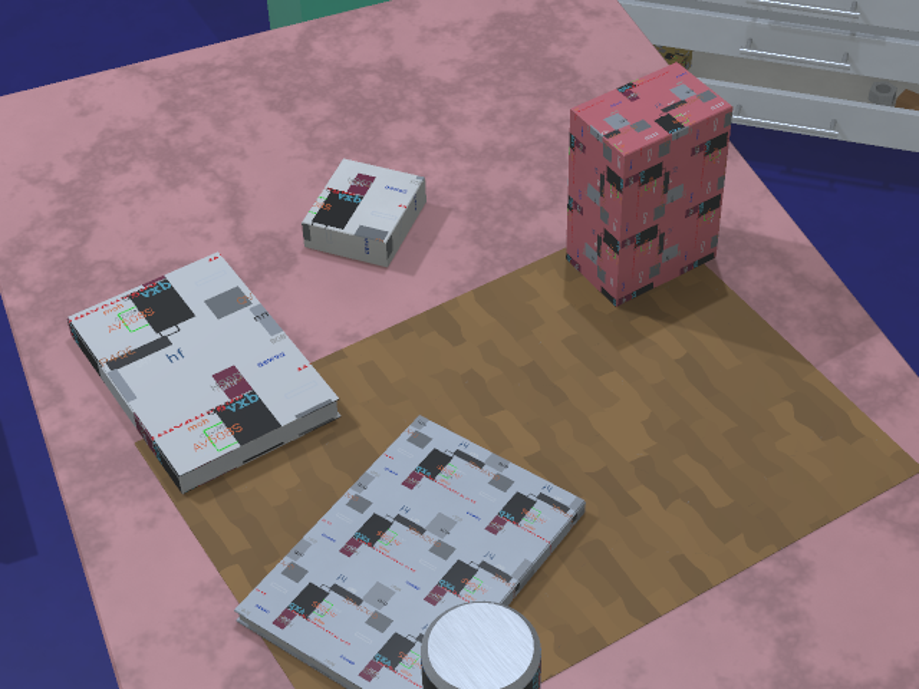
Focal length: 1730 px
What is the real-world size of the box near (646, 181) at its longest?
0.16 metres
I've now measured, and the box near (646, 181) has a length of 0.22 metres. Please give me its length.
0.22 metres
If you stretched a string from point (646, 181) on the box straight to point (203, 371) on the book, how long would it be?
0.46 metres
